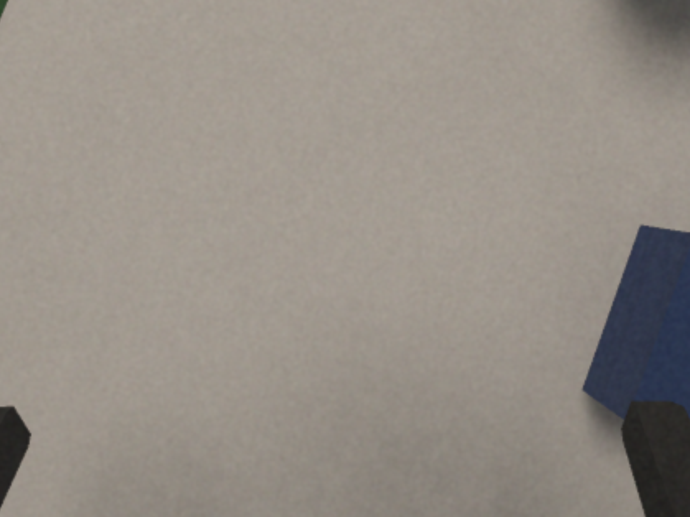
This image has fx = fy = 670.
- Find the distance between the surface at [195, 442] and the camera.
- Around 14.7 cm.
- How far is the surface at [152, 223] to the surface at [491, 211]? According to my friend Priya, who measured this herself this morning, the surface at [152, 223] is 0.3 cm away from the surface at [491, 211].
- I think there's been a mix-up: it looks like 7.2 cm, not 0.3 cm.
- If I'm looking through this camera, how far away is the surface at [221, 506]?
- I'd say 15 cm.
